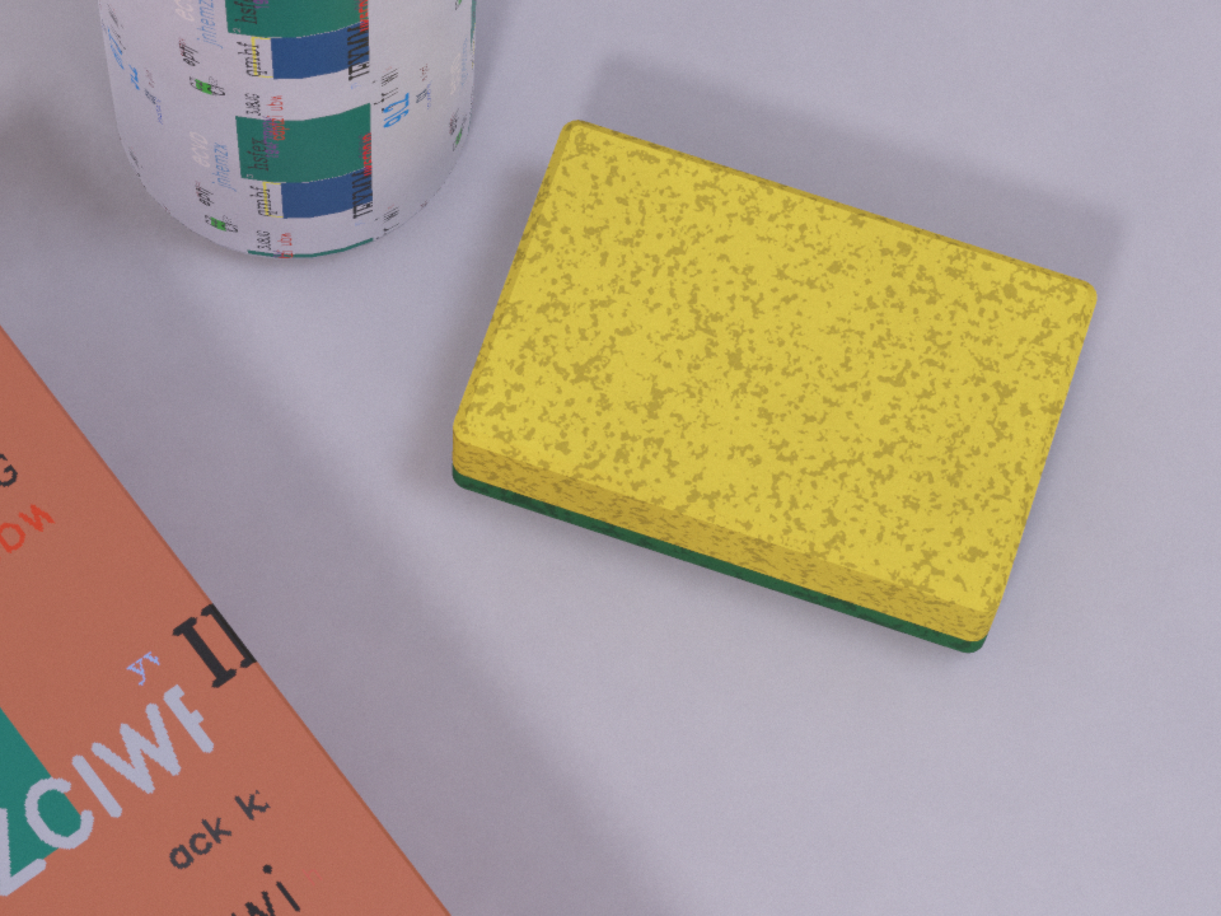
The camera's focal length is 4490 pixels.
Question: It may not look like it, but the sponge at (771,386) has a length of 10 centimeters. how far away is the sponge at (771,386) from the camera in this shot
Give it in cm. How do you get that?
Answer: Actual size ≈ 10.0 cm, as given
Edges: (502, 295), (1040, 472)
Apparent size = √((1040 − 502)² + (472 − 295)²) = 566 px
Depth = focal length × actual size ÷ apparent size = 4490 × 10.0 ÷ 566 = 79.3 cm
